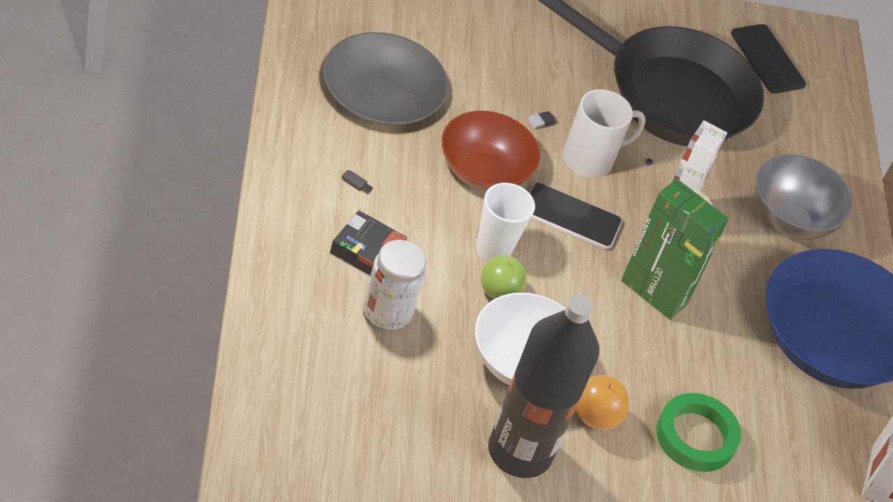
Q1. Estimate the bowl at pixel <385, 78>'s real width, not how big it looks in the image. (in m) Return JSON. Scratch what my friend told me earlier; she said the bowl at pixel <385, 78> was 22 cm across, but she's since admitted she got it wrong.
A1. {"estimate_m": 0.19}

